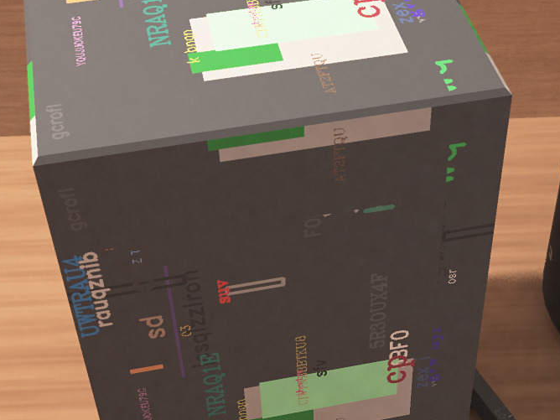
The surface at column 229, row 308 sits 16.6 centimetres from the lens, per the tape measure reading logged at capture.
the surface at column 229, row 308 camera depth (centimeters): 16.6
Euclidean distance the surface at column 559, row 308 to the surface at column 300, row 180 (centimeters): 22.8
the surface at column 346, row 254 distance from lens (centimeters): 16.3
